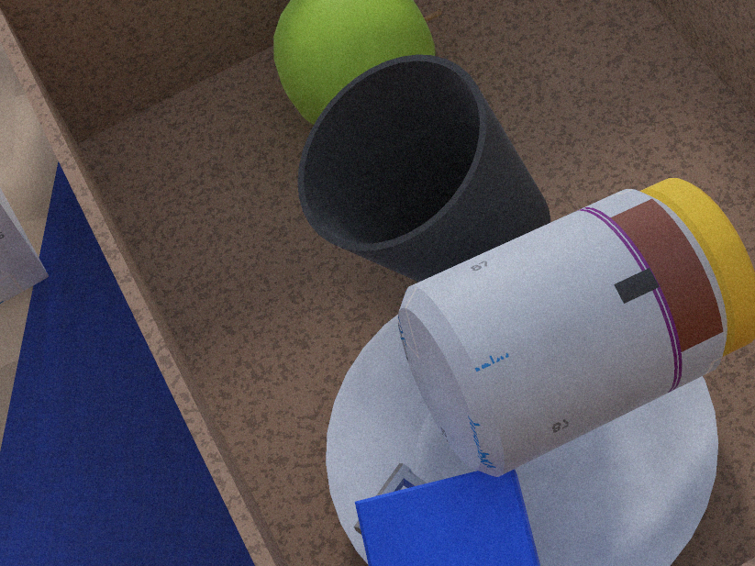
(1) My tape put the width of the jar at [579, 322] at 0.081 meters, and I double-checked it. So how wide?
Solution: 0.081 meters
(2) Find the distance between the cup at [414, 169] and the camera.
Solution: 0.715 meters
